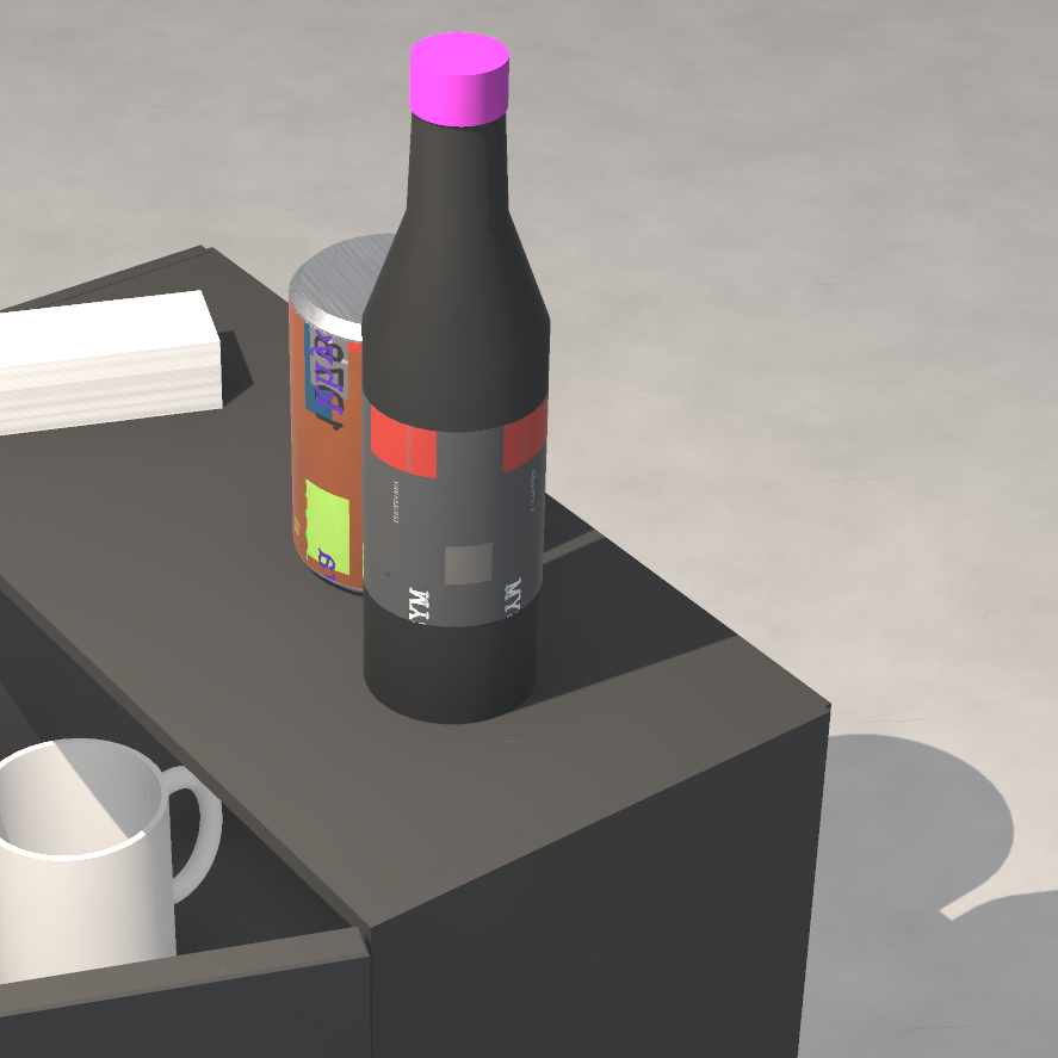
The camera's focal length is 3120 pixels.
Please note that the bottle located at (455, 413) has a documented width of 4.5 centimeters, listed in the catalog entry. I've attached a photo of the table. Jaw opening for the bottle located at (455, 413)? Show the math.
True size = 4.5 cm (as stated)
So the width is 4.5 cm.
